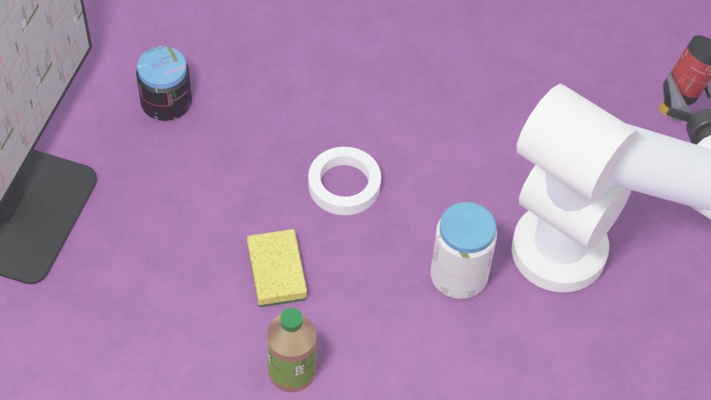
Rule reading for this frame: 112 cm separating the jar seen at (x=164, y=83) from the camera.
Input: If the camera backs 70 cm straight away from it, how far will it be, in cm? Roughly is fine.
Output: 182
